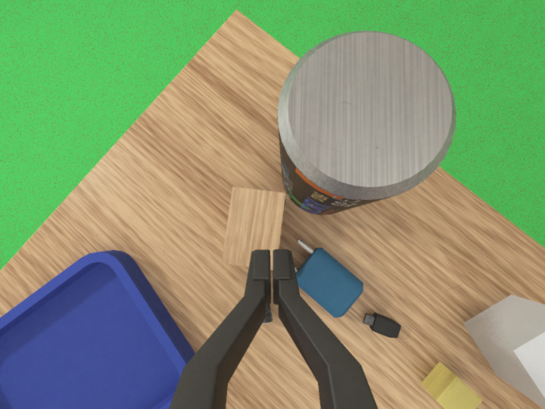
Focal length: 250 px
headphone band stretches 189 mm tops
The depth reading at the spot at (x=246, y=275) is 208 mm.
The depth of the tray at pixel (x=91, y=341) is 207 mm.
